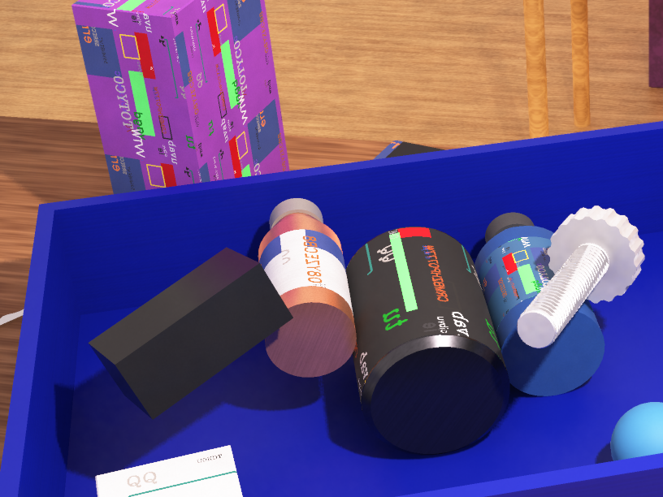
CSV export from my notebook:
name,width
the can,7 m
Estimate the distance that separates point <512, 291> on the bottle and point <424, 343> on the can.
8 cm
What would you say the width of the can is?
7 m can't be right. It looks like about 7 cm.
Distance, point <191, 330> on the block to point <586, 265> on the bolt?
19 cm
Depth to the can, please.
73 cm
